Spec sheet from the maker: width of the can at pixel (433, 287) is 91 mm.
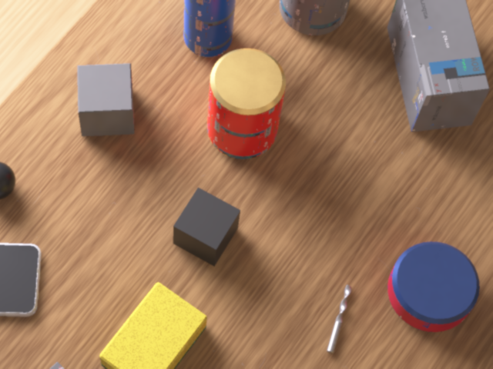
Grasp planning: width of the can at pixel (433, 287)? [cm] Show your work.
True size ≈ 9.1 cm (given)
So the width is 9.1 cm.
